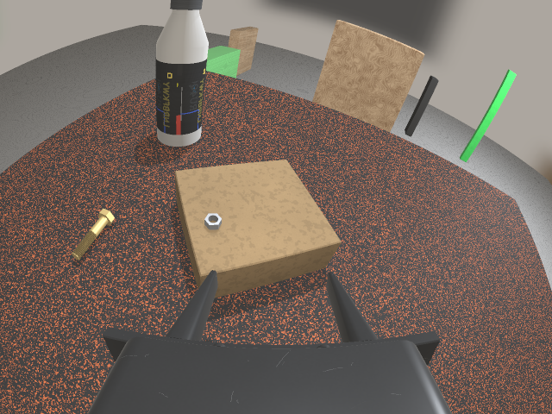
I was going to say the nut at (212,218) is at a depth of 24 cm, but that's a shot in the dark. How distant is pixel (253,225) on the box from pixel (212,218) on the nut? about 3 cm
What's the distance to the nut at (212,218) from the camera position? about 17 cm
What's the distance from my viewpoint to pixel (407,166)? about 36 cm
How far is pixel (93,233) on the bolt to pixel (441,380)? about 29 cm
